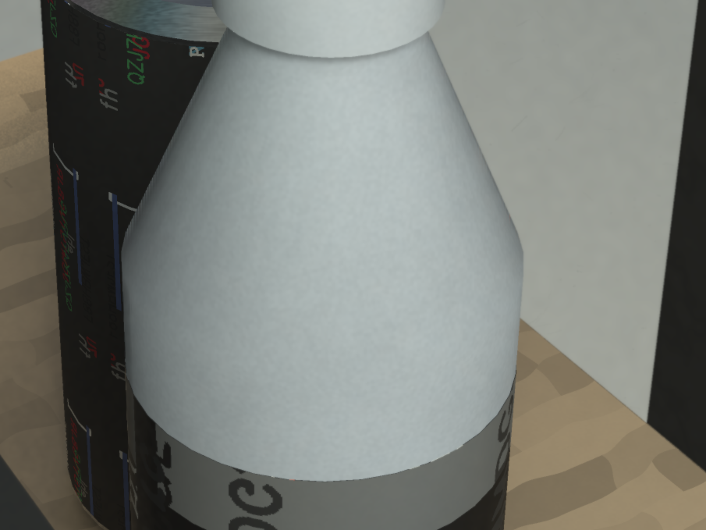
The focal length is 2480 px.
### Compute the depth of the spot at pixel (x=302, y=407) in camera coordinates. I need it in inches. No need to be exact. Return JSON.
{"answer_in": 13}

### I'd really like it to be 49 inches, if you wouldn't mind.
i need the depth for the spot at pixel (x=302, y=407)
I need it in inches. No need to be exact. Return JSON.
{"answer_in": 13}

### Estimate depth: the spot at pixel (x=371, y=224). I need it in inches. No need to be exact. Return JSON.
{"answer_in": 12}

